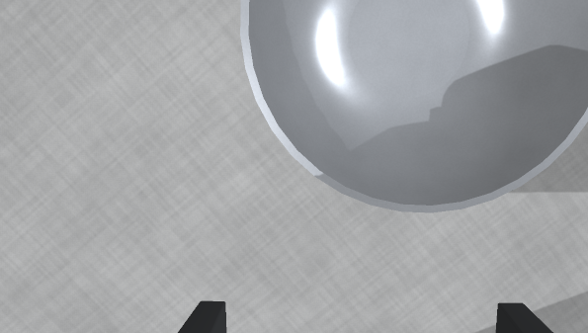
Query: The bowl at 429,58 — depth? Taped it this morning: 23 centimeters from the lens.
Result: 23 centimeters.
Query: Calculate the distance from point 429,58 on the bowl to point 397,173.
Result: 5.6 centimeters.
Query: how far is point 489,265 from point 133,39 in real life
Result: 19.9 centimeters.
